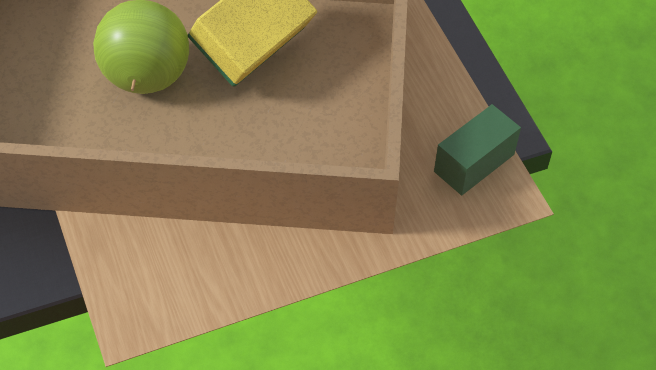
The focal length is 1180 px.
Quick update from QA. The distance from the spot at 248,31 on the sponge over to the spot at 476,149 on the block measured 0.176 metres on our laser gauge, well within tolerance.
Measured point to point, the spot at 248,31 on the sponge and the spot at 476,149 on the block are 0.176 metres apart.
